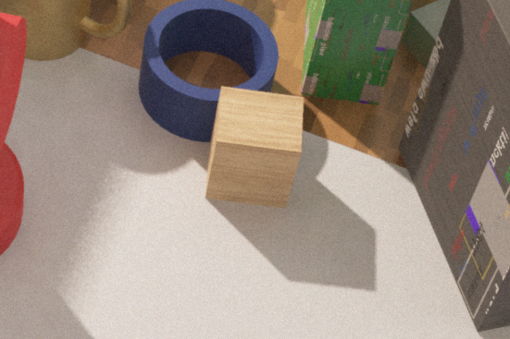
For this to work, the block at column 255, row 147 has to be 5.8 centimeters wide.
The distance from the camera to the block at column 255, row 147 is 101.7 centimeters.
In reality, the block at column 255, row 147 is 6.1 centimeters wide.
